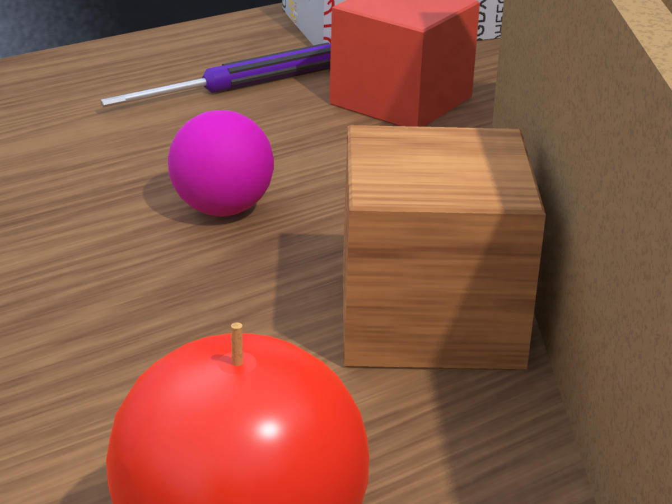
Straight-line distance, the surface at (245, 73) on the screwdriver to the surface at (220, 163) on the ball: 12.6 cm.
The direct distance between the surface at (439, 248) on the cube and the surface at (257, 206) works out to 12.3 cm.
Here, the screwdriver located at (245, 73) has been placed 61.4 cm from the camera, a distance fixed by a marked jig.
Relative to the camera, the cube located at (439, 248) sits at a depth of 40.4 cm.
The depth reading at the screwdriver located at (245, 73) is 61.4 cm.
